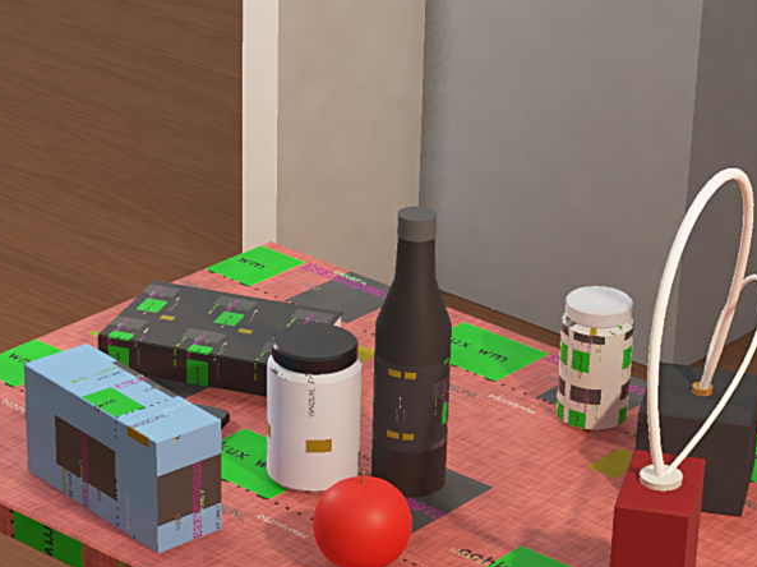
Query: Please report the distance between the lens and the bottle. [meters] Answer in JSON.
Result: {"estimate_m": 2.05}
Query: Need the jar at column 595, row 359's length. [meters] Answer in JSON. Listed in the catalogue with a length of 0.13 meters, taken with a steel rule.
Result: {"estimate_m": 0.13}
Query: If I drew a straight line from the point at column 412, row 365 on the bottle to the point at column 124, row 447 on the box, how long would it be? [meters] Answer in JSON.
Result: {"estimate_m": 0.25}
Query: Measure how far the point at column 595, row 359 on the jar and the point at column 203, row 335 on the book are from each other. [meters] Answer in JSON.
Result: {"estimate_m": 0.37}
